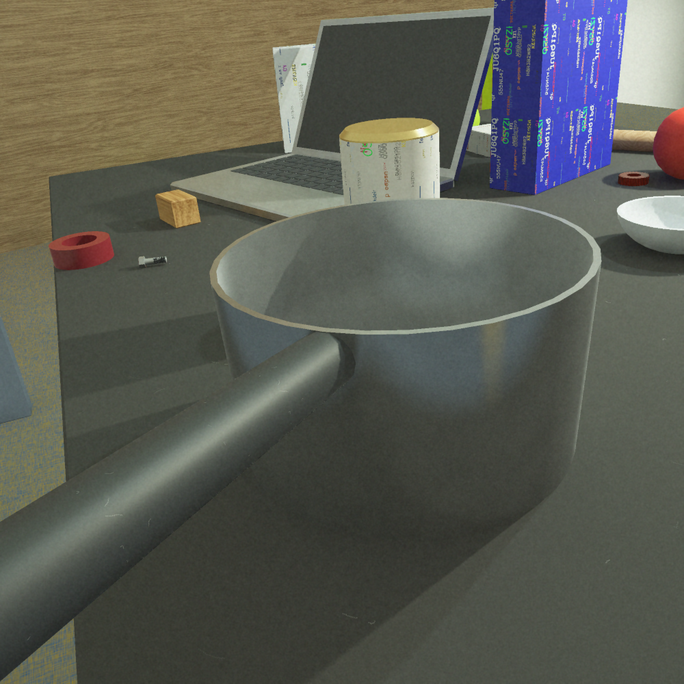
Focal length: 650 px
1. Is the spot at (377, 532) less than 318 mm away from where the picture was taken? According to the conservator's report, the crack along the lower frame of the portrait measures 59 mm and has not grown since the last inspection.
yes
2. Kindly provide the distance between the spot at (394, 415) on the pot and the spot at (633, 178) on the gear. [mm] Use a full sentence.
The distance from the spot at (394, 415) on the pot to the spot at (633, 178) on the gear is 577 mm.
